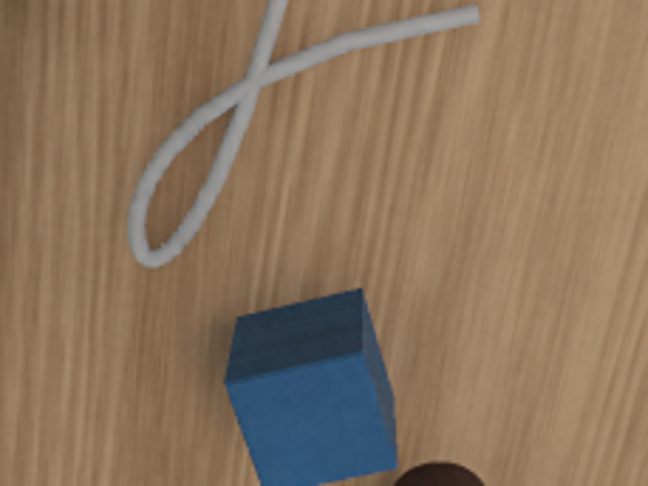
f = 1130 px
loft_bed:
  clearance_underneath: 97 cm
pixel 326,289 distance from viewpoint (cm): 40.1
